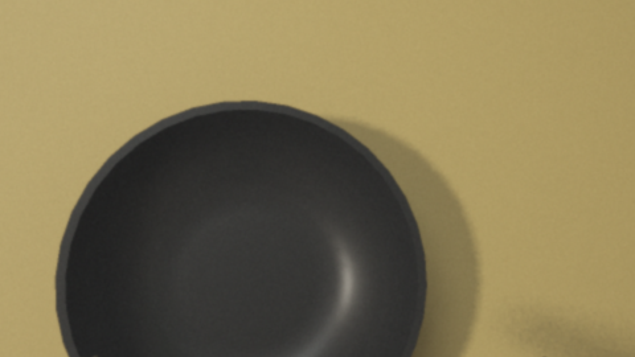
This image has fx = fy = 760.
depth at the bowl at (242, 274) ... 0.268 metres
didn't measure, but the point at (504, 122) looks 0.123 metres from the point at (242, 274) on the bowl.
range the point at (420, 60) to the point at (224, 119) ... 0.082 metres
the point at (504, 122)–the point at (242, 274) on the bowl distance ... 0.115 metres
